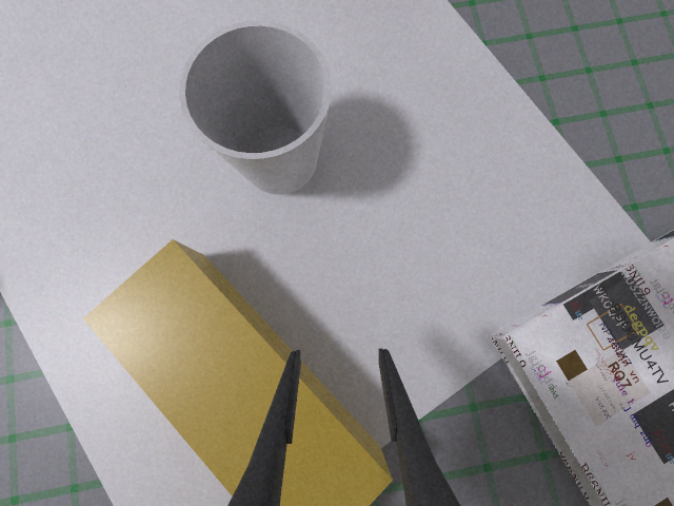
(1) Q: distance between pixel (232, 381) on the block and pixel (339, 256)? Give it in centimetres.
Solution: 10.2
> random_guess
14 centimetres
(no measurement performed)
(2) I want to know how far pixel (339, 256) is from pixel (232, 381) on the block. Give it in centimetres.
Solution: 10.2
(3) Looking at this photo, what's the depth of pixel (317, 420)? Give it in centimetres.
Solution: 18.5
